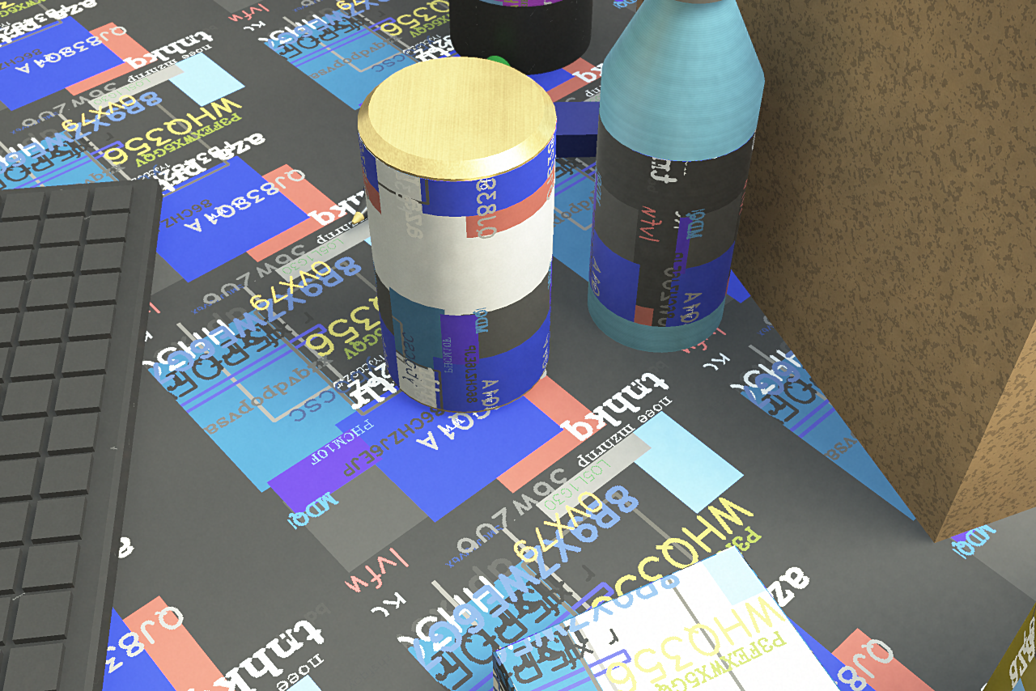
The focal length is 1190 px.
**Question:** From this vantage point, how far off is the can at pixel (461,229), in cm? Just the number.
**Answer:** 38.9

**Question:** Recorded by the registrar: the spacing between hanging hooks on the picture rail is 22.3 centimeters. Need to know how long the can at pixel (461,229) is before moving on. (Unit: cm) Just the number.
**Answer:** 13.2

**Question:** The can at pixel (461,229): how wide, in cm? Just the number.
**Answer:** 6.3

